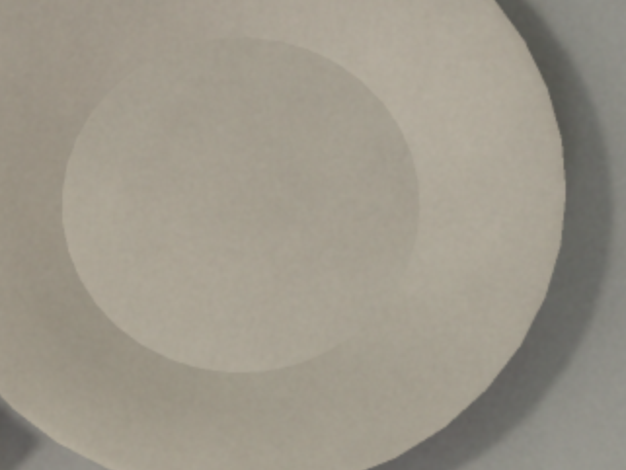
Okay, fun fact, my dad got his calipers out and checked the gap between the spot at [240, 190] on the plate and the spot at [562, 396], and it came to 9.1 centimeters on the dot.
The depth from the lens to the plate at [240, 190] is 65.7 centimeters.
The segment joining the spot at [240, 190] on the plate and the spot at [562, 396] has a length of 9.1 centimeters.
